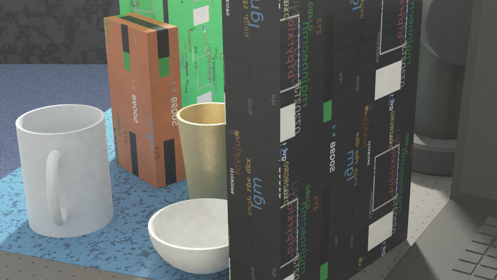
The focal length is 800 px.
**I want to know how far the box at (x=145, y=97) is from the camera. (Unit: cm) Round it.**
84cm.

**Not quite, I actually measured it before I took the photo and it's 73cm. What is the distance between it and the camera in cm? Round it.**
73cm.

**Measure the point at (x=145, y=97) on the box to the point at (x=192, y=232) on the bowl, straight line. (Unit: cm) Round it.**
15cm.

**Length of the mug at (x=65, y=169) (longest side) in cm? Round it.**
12cm.

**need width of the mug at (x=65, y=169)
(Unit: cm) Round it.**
7cm.

